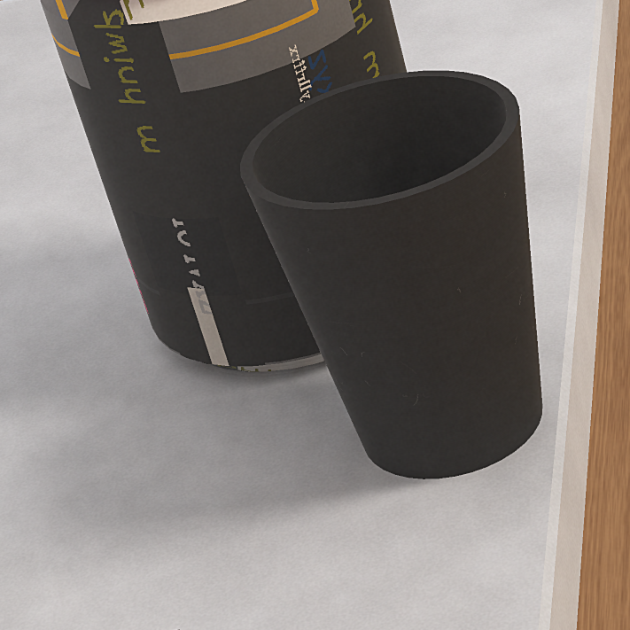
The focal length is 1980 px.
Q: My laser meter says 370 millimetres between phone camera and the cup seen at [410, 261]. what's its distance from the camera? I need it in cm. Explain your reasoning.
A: Distance from the camera = 37.0 cm (from the question)
Answer: 37.0 cm
